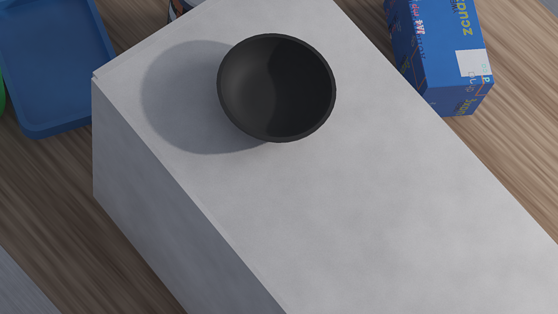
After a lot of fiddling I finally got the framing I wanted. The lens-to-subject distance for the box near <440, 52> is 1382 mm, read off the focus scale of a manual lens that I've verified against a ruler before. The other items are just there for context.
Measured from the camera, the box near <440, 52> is 1382 mm away.
